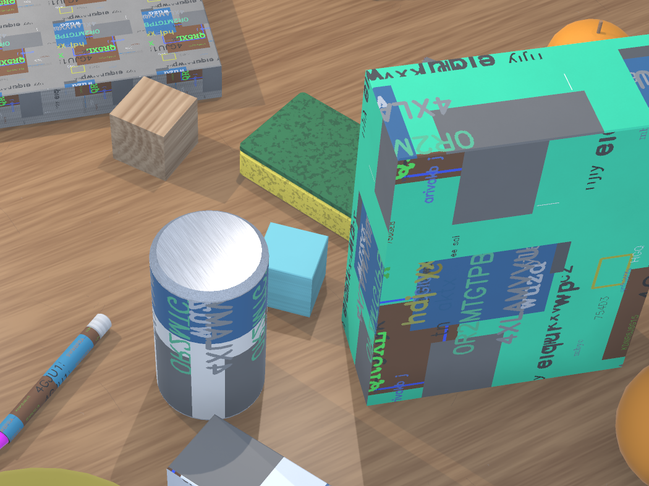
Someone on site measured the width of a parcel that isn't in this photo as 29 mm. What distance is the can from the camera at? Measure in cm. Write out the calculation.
Actual size ≈ 6.4 cm
Endpoints: (152, 315), (266, 315)
Apparent size = 266 - 152 = 114 px
Focal length ≈ 1480 px
Distance = focal length · actual size / apparent size = 1480 · 6.4 / 114 = 83.1 cm
